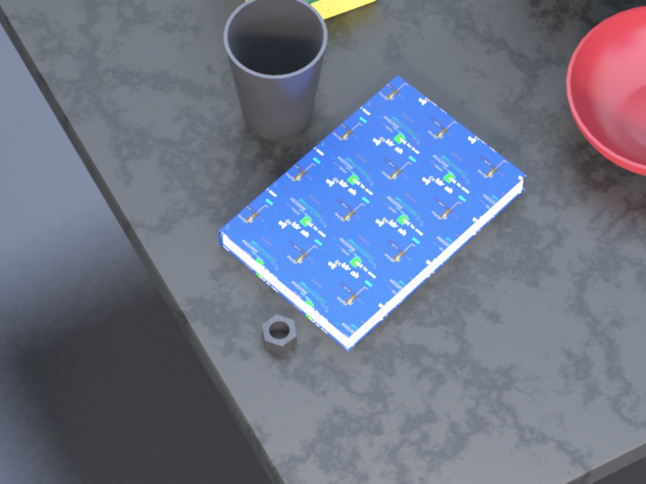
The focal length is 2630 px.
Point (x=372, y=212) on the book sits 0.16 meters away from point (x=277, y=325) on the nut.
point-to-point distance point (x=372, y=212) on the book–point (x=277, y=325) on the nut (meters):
0.16
